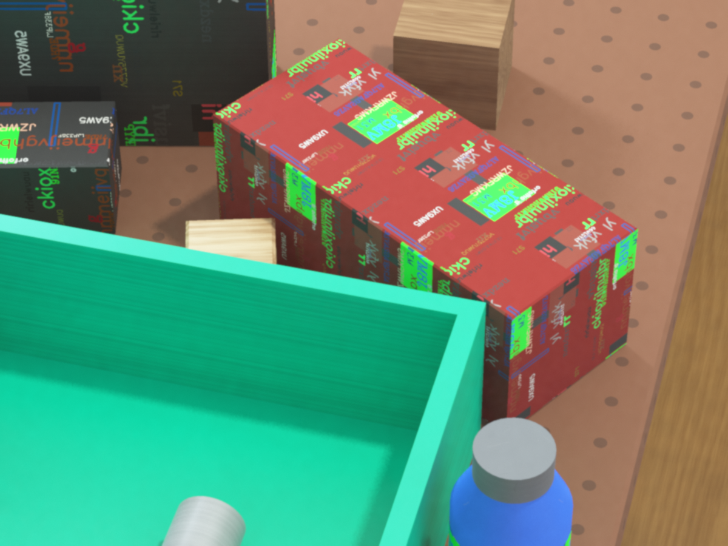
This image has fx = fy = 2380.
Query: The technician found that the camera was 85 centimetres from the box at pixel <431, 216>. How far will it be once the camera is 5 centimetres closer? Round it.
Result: 80 centimetres
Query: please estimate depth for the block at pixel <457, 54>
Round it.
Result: About 95 centimetres
